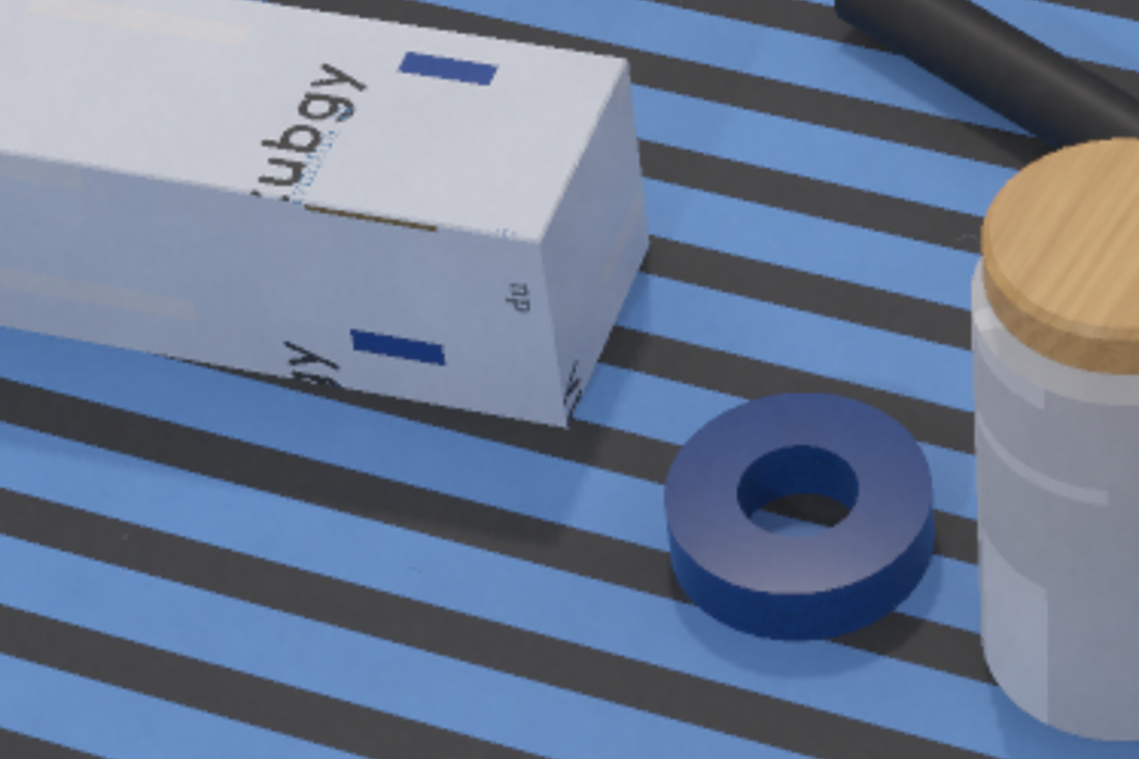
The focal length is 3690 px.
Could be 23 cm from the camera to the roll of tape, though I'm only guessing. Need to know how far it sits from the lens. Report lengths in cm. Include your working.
True size ≈ 6.9 cm
Edges: (668, 516), (933, 516)
Size in the image = 933 − 668 = 265 px
Distance from the camera = focal length × true size ÷ size in the image = 3690 × 6.9 ÷ 265 = 96.1 cm
